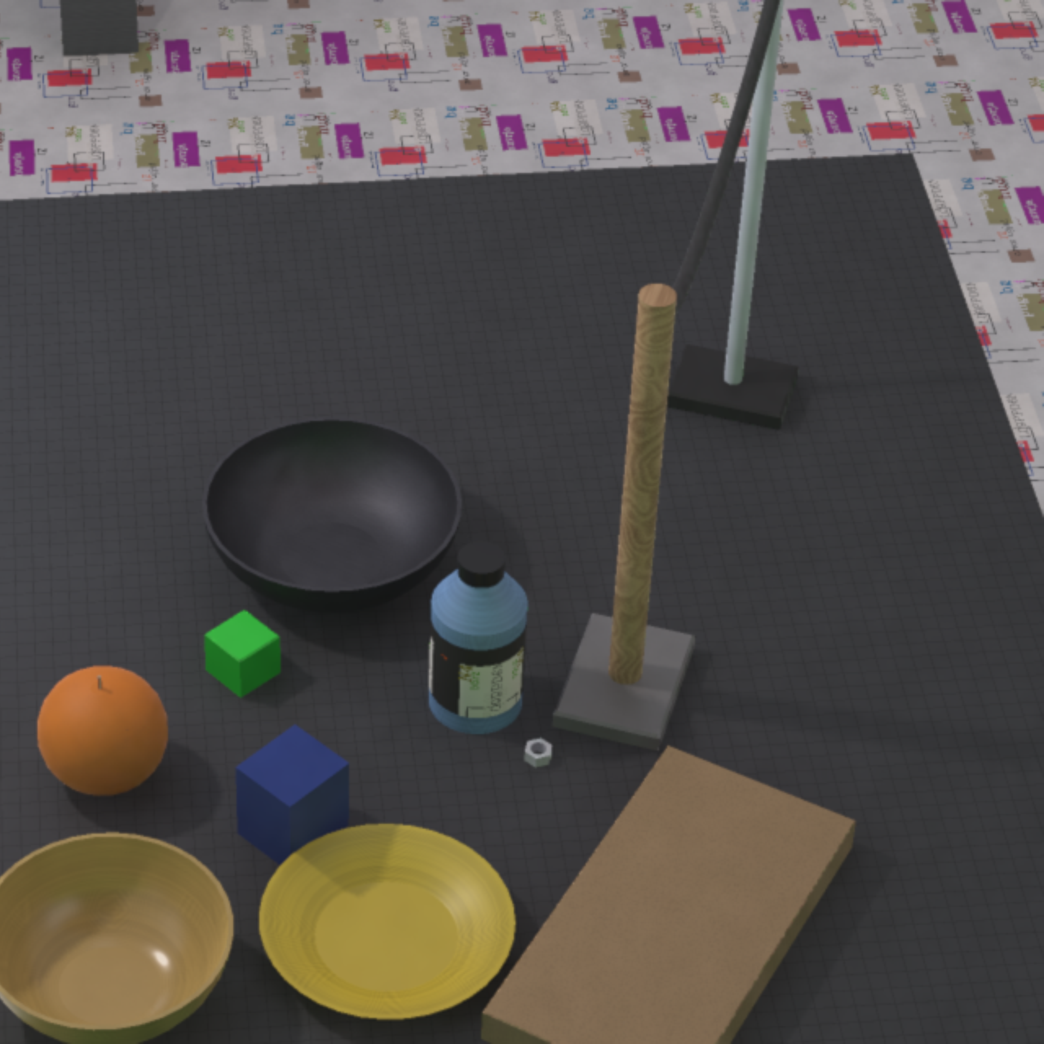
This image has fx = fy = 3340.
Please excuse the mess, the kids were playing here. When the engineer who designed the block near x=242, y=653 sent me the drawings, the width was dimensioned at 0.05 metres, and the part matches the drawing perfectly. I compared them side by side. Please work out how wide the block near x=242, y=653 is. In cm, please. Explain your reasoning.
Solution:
Actual size = 5.0 cm (from the question)
So the width is 5.0 cm.
